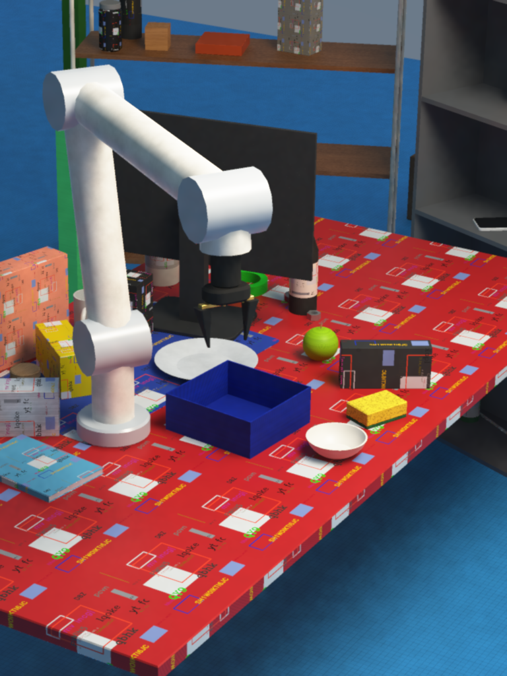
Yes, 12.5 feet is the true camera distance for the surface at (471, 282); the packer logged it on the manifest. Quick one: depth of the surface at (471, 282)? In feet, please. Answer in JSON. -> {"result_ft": 12.5}
